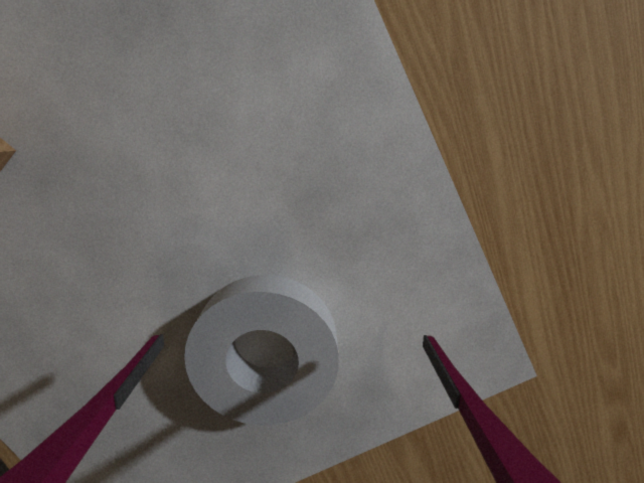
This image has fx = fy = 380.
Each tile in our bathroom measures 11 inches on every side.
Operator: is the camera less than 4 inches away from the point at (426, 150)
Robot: No
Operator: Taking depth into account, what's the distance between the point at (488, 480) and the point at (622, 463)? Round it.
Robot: ~3 inches
